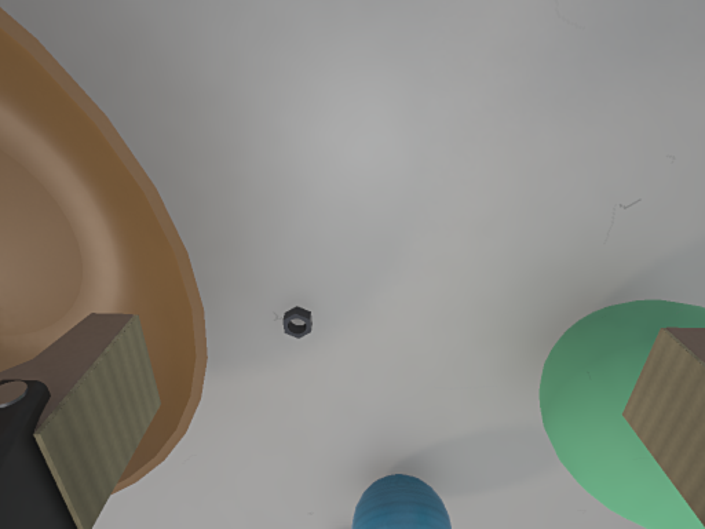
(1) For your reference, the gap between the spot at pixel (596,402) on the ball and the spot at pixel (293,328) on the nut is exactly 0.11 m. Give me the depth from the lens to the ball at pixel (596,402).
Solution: That's 0.126 m.
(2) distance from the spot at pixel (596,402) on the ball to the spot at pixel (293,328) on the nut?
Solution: I'll go with the given 0.11 m.
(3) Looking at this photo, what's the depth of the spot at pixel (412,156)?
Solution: 0.14 m.
